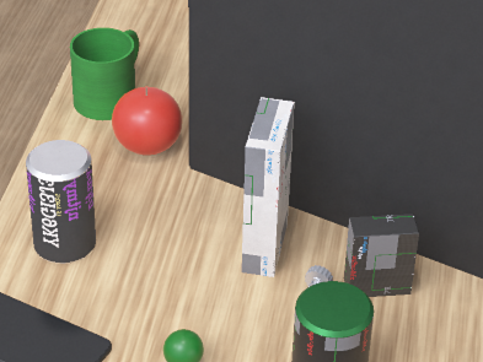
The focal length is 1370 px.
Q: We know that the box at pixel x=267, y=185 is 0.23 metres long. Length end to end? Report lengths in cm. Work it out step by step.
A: Actual size ≈ 23.0 cm (from the question)
So the length is 23.0 cm.
